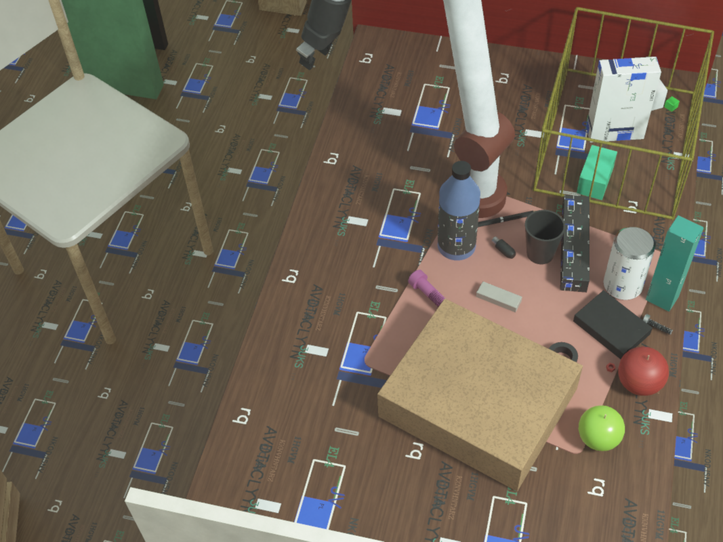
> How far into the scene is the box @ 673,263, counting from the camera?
About 1.67 m.
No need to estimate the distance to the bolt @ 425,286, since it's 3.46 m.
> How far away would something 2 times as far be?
That comes to 6.92 m.
